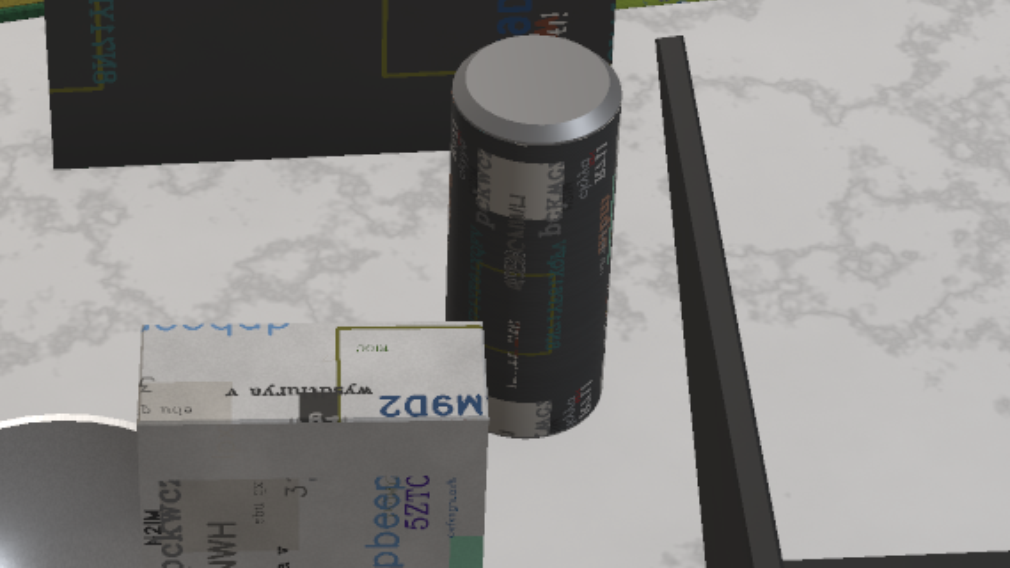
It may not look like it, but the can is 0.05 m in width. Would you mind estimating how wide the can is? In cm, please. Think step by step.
True span: about 5.0 cm (your figure)
So the width is 5.0 cm.
